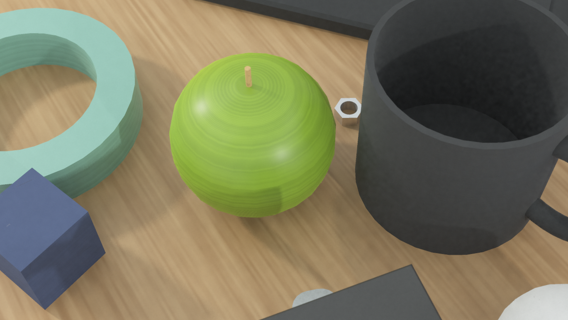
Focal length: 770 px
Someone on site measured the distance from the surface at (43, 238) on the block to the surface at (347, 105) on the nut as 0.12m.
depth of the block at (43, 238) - 0.23m
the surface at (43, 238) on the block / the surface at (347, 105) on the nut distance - 0.12m
